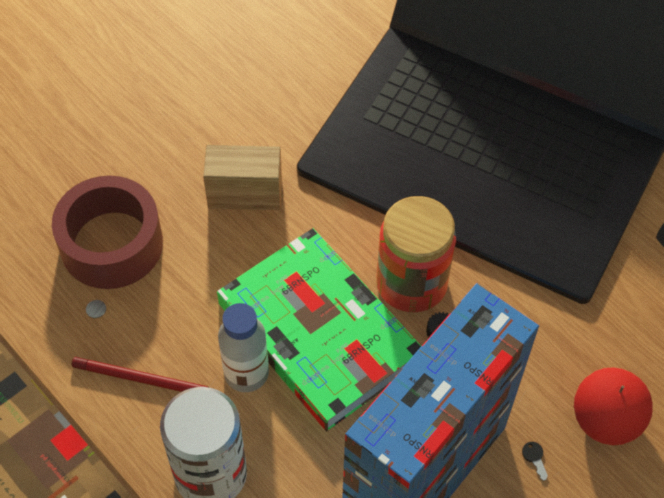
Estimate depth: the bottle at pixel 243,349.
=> Maybe 108.7 centimetres.
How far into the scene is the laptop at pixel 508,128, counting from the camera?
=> Around 130.3 centimetres.
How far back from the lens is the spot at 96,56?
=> Roughly 136.6 centimetres from the viewpoint.
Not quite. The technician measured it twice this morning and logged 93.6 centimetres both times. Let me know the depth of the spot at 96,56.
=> 93.6 centimetres from the camera.
